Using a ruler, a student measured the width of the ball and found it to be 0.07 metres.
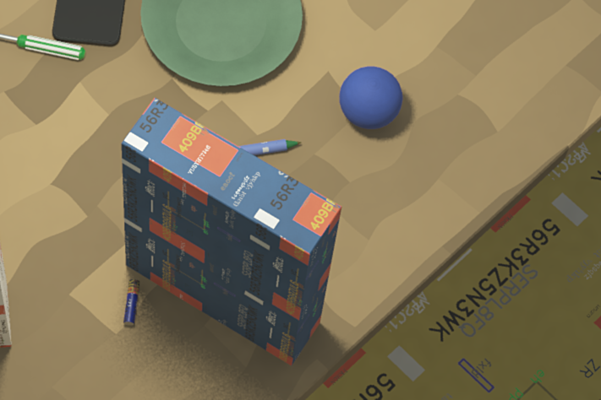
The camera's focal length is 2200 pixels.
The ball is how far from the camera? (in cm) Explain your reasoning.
Actual span = 7.0 cm (your figure)
Opposite edges: (339, 97), (401, 97)
Span in pixels = 401 - 339 = 62 px
Depth = focal length × actual span / span in pixels = 2200 × 7.0 / 62 = 248.4 cm
